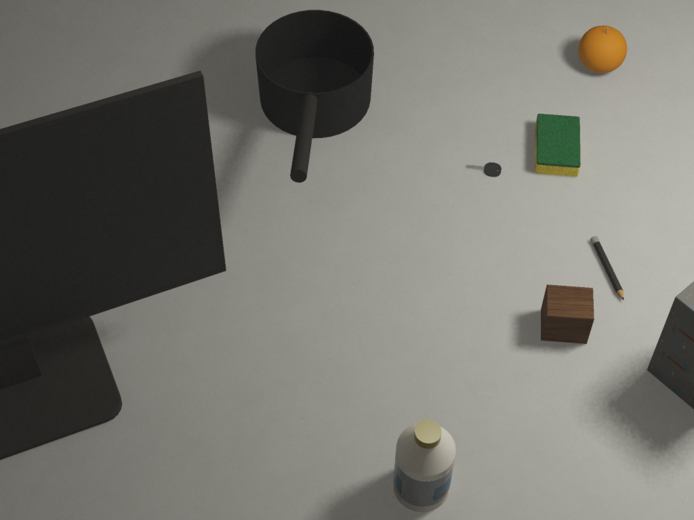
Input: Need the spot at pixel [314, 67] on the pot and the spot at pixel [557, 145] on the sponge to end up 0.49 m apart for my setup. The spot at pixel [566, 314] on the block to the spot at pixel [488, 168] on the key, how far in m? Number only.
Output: 0.3
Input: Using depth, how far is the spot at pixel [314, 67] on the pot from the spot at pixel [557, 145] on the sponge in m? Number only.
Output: 0.39
